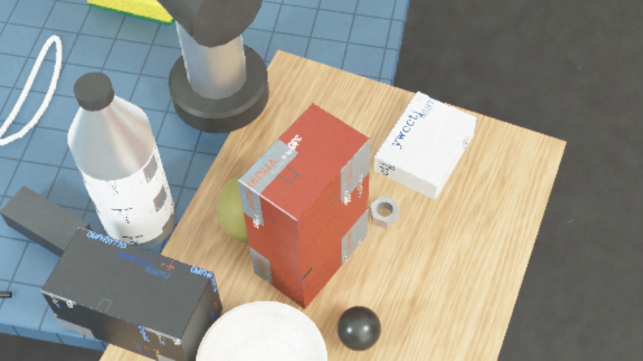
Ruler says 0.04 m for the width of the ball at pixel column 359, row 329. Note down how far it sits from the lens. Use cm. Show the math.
True span = 4.0 cm (from the question)
Edge pixels: (337, 333), (379, 323)
Span in the image = √((379 − 337)² + (333 − 323)²) = 43 px
Focal length ≈ 950 px
Distance from the camera = focal length × true span ÷ span in the image = 950 × 4.0 ÷ 43 = 88.4 cm
